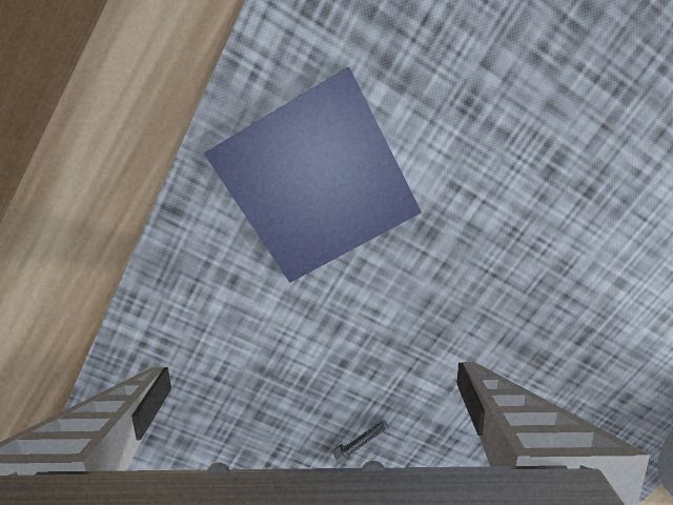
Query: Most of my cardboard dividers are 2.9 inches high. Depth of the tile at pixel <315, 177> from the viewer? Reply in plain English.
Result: 6.8 inches or so.
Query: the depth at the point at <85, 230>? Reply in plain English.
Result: 7.2 inches from the camera.
